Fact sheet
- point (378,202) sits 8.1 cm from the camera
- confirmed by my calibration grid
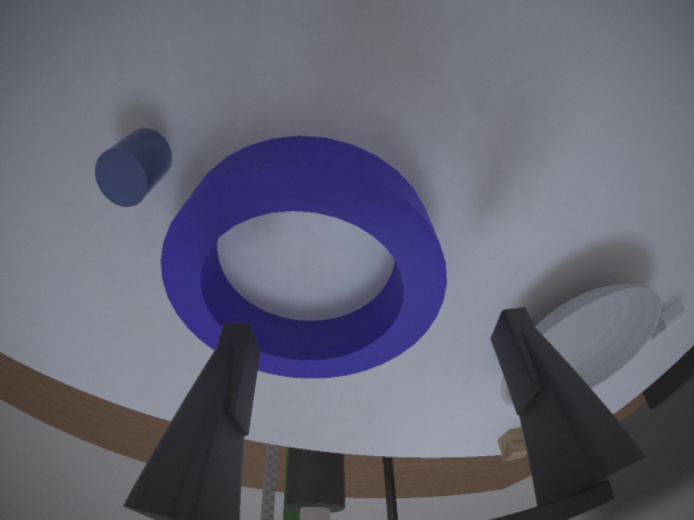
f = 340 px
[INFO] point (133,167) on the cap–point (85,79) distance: 3.9 cm
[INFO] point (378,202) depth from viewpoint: 8.1 cm
